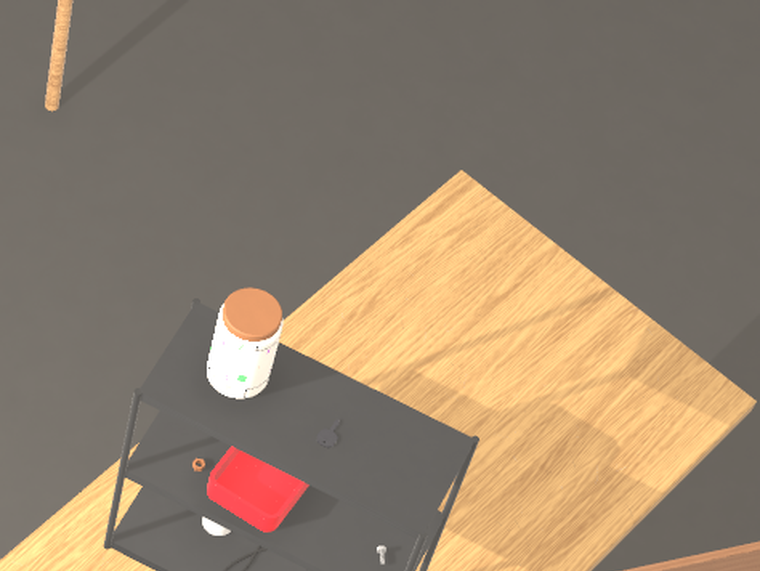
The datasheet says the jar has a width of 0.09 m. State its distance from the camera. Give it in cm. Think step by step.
Real size = 9.0 cm (given)
Endpoints: (213, 335), (274, 350)
Size in pixels = √((274 − 213)² + (350 − 335)²) = 63 px
Focal length ≈ 2710 px
Distance from the camera = focal length × real size ÷ size in pixels = 2710 × 9.0 ÷ 63 = 387.1 cm
